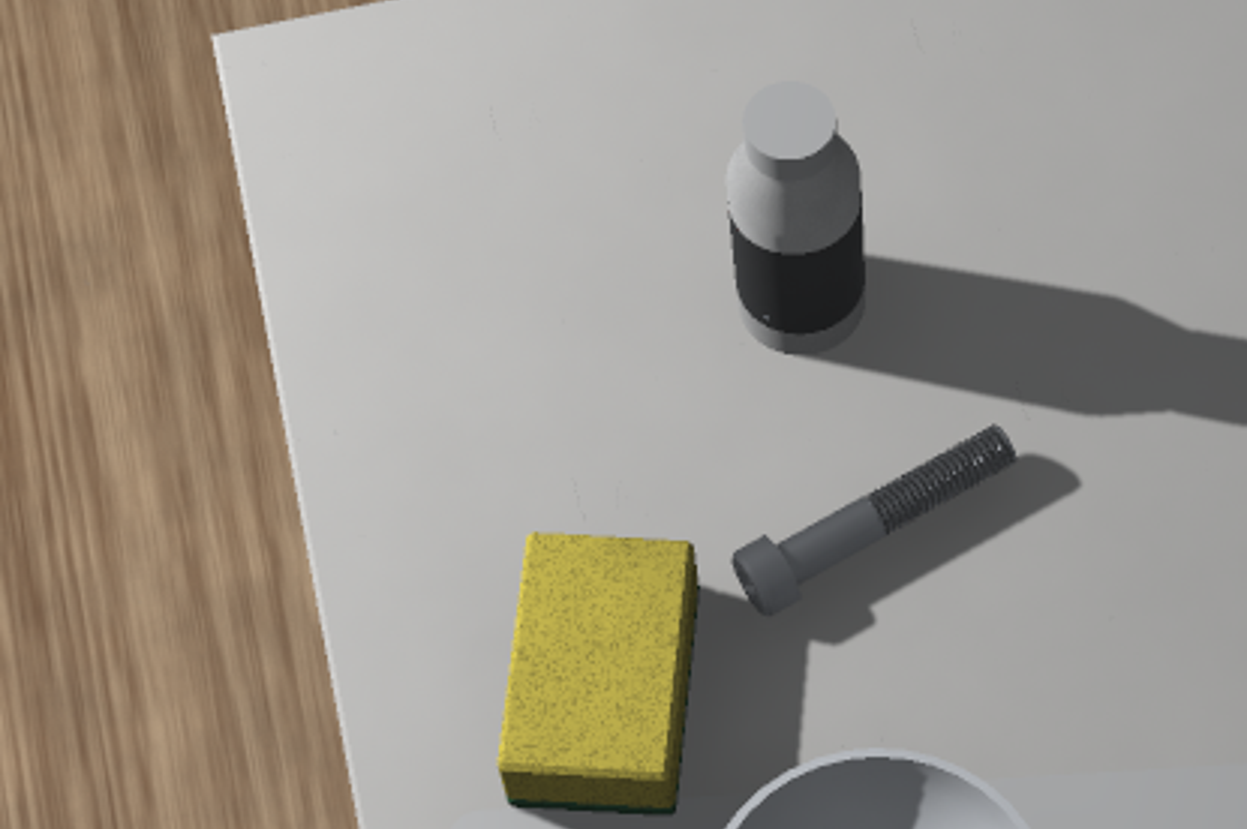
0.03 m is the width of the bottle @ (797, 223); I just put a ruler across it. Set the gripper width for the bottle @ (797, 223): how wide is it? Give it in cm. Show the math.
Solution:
Actual span = 3.0 cm (given)
There's nothing to calculate: the width is 3.0 cm.
